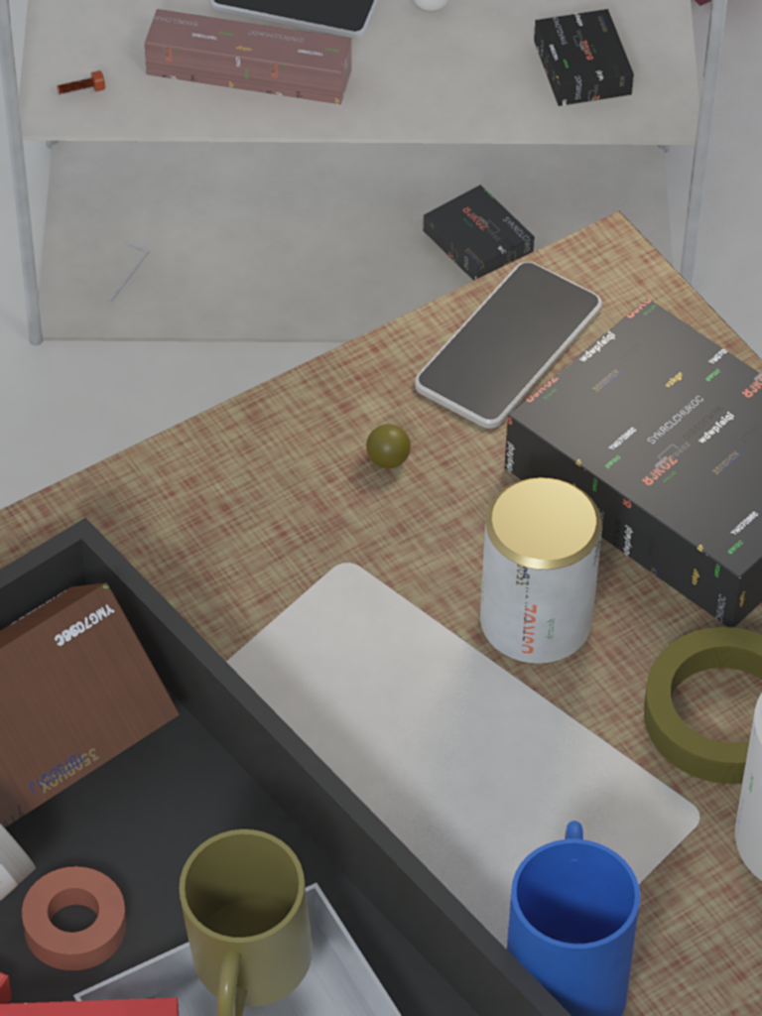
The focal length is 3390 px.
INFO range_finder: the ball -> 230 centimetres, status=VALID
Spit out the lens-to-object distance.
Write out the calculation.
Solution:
Distance from the camera = 230.0 cm (your figure)
No estimate is needed, so the answer is 230.0 cm.
